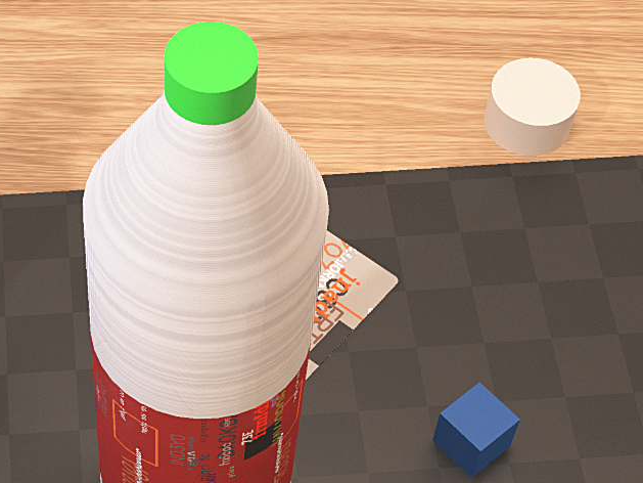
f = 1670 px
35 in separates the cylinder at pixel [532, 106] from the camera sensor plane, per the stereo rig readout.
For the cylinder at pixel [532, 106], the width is 1.8 in.
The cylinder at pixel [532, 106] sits 35 in from the camera.
